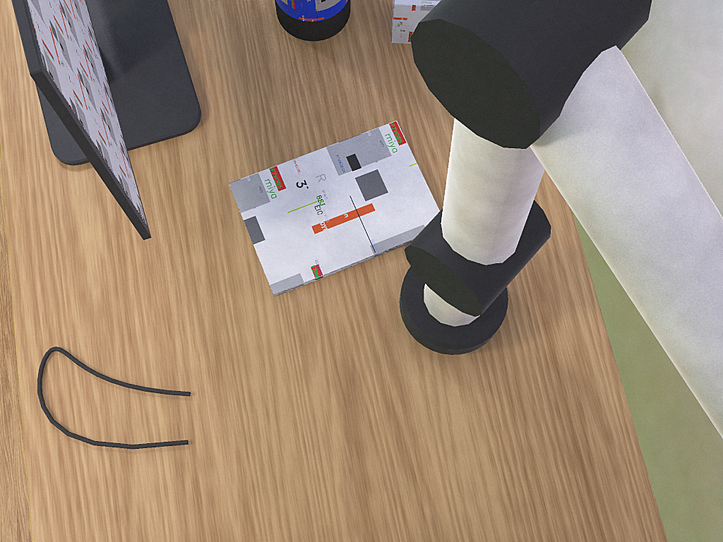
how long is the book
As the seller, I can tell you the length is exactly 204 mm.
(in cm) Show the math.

Real size = 20.4 cm (your figure)
No estimate is needed, so the answer is 20.4 cm.
